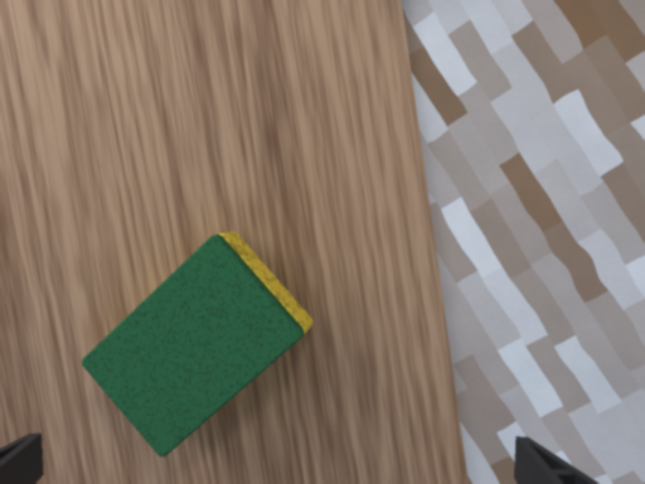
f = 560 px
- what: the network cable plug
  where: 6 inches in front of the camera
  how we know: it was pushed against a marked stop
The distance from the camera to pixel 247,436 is 10 inches.
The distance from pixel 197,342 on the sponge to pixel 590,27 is 8 inches.
